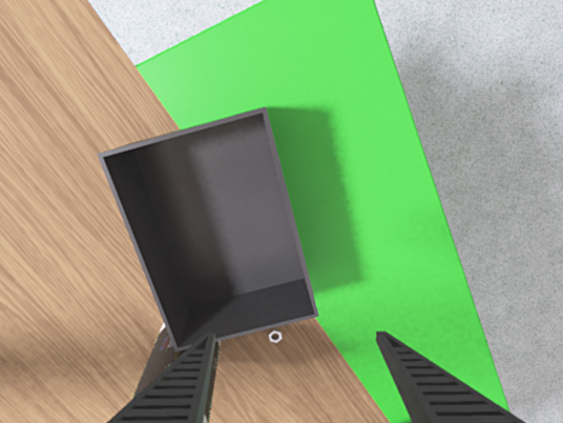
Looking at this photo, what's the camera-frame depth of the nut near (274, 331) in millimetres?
290
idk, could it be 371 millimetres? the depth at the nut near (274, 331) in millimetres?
290
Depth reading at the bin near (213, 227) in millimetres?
264
